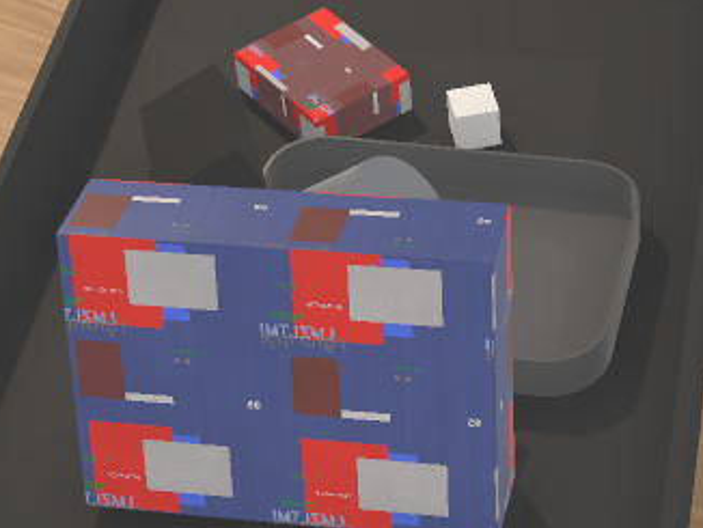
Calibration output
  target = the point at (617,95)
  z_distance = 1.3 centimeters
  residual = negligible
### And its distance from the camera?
It looks closer to 150 centimeters, so I'd double-check that 1.3 centimeters.

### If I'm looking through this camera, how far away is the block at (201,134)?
Roughly 143 centimeters.

